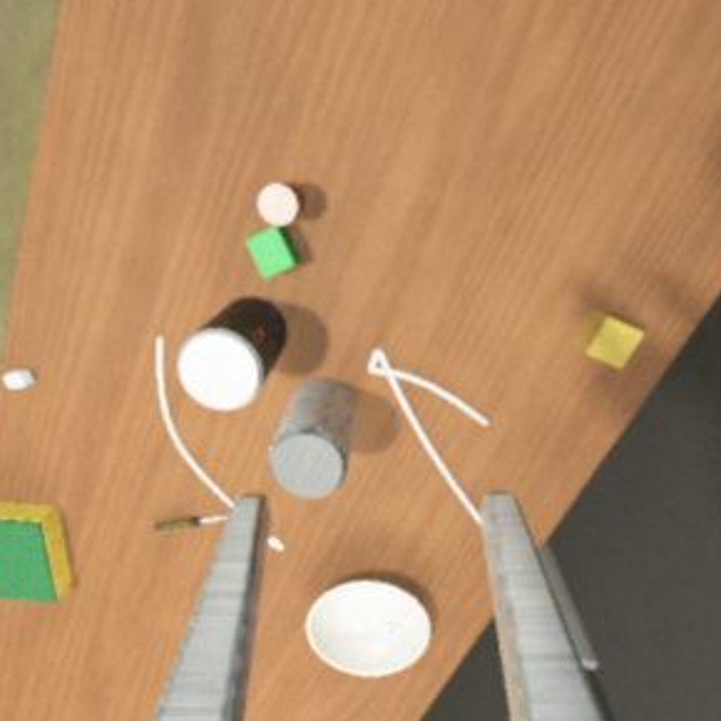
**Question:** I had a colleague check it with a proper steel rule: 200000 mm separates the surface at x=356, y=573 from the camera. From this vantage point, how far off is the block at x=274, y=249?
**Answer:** around 484 mm

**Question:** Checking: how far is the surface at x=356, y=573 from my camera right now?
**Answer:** 200000 mm can't be right. It looks like about 630 mm.

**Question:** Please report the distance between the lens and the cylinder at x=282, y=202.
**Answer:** around 459 mm

